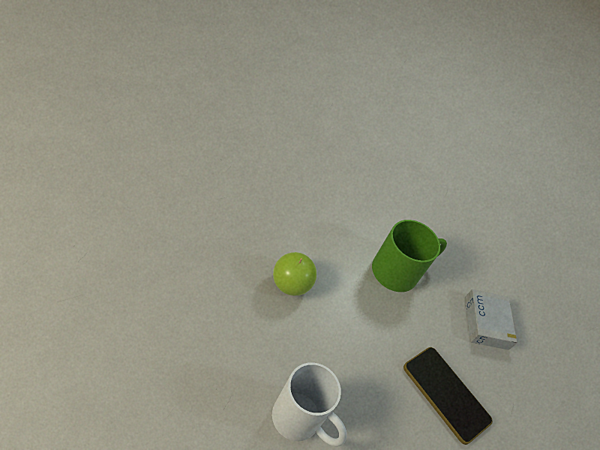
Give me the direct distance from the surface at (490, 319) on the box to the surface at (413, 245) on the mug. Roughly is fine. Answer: 18 centimeters.
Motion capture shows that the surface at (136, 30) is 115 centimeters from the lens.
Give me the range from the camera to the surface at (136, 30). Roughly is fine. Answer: 115 centimeters.
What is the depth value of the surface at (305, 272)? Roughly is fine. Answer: 81 centimeters.
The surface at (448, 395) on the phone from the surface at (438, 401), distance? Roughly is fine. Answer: 2 centimeters.
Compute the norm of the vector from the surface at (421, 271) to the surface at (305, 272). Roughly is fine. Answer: 19 centimeters.
